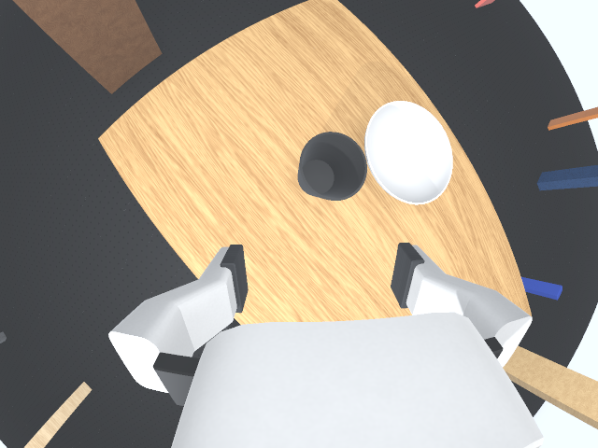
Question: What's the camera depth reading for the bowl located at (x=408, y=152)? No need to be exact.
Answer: About 0.43 metres

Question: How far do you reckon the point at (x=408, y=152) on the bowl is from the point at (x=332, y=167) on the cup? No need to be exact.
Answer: About 0.15 metres

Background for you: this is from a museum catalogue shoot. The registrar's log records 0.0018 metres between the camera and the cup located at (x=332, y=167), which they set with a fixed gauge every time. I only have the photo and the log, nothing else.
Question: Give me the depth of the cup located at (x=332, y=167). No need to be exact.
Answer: About 0.4 metres, going by the photo. Is 0.0018 metres a typo?

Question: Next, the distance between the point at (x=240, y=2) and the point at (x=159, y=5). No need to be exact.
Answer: About 0.54 metres

